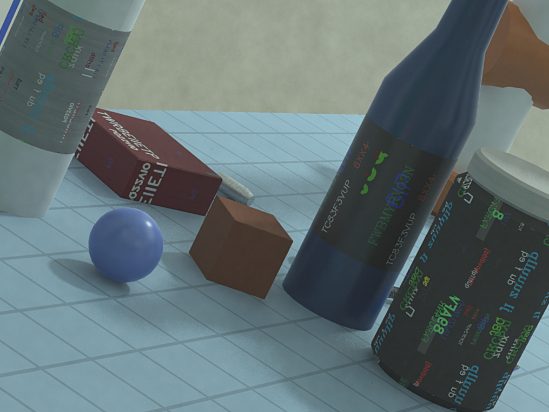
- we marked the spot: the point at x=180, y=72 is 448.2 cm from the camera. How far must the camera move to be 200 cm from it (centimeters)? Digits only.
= 248.2
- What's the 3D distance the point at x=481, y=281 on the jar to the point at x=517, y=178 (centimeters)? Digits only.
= 6.8
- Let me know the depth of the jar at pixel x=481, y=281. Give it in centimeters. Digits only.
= 135.9
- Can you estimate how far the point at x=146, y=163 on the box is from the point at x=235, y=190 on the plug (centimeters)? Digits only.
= 14.4
